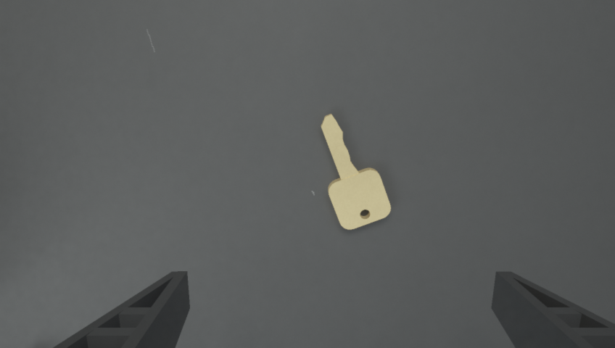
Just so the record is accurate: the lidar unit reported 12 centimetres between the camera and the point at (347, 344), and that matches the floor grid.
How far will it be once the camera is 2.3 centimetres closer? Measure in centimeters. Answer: 9.7 centimetres
